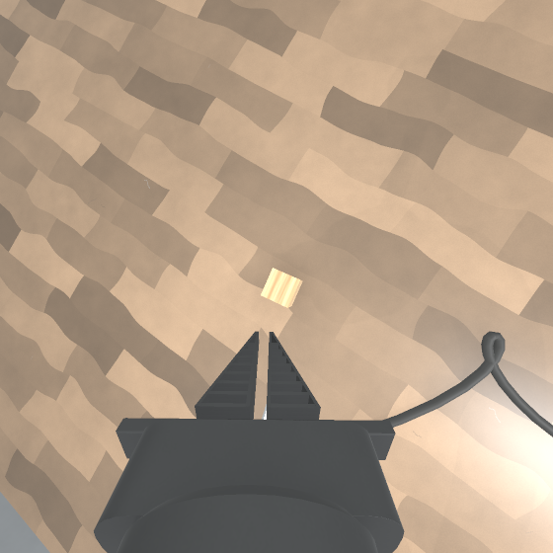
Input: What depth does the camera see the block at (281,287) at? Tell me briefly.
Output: 18.3 cm from the camera.
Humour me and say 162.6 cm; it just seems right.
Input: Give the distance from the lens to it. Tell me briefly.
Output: 18.3 cm or so.
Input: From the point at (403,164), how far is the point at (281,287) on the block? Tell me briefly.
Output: I get 14.6 cm.
